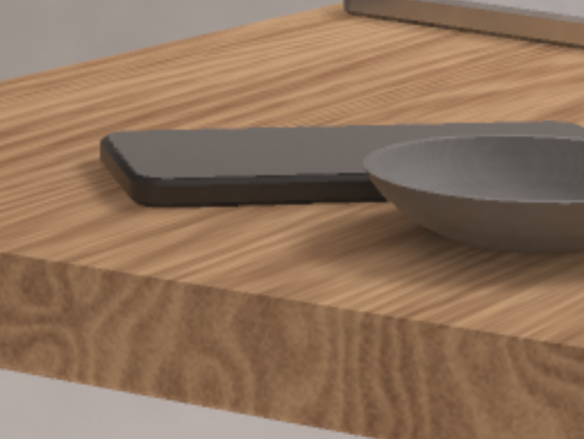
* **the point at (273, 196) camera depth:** 75.4 cm
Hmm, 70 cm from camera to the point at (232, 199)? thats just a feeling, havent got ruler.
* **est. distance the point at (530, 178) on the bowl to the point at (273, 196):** 7 cm
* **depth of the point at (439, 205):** 69 cm
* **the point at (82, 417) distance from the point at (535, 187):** 222.4 cm
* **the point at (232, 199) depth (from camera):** 75.1 cm
